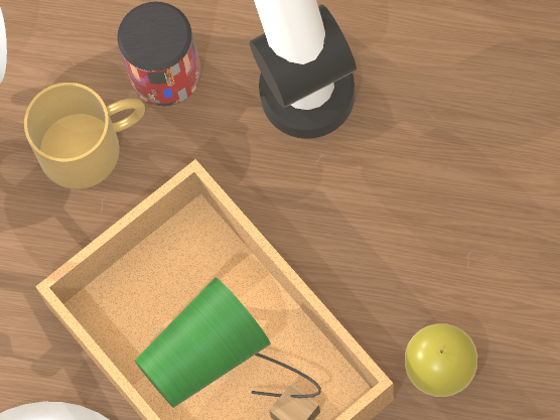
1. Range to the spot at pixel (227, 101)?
about 2.36m
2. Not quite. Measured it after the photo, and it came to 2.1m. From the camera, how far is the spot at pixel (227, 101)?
2.1m
